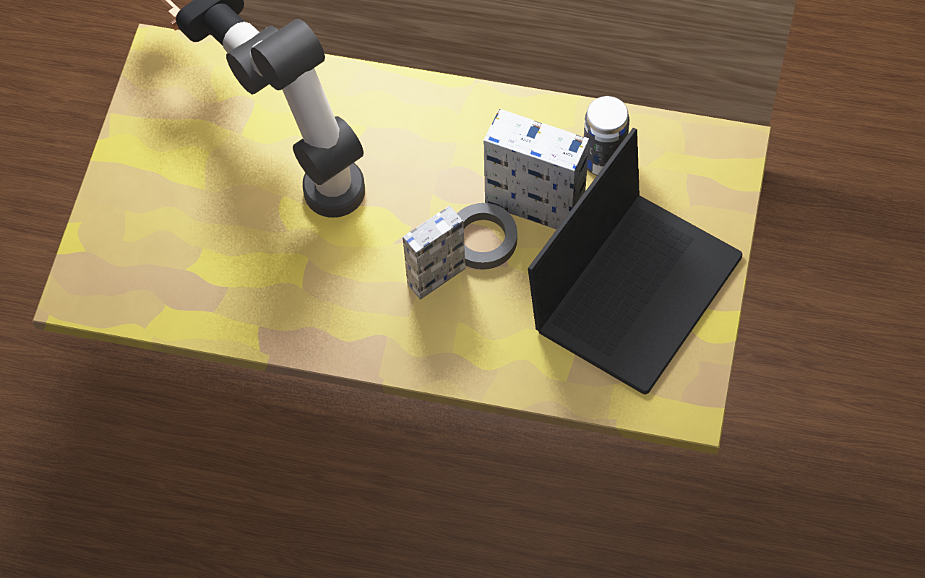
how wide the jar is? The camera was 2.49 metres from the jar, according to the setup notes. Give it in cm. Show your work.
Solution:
Depth ≈ 249.0 cm (given)
Endpoints: (584, 135), (626, 135)
Size in the image = 626 − 584 = 42 px
Focal length ≈ 1910 px
True size = depth × size in the image ÷ focal length = 249.0 × 42 ÷ 1910 = 5.5 cm
